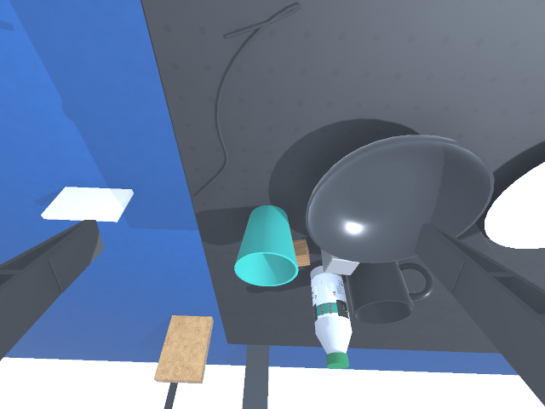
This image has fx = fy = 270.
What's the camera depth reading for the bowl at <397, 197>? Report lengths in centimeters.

33.3 centimeters

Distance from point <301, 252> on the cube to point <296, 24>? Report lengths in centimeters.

27.7 centimeters

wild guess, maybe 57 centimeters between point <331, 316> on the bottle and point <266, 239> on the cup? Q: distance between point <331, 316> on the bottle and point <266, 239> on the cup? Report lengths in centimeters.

17.8 centimeters

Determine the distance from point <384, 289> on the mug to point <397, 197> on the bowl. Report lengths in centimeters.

13.1 centimeters

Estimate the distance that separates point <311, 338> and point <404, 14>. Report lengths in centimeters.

69.8 centimeters

